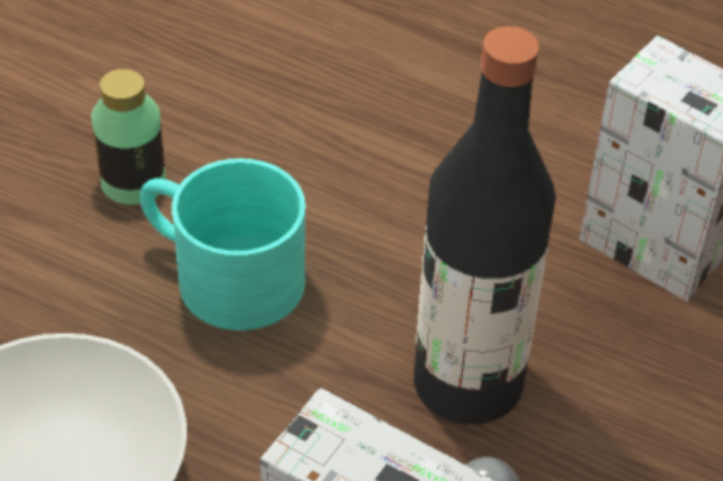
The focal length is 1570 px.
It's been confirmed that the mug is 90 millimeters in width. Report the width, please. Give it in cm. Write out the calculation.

Physical span = 9.0 cm (as stated)
So the width is 9.0 cm.
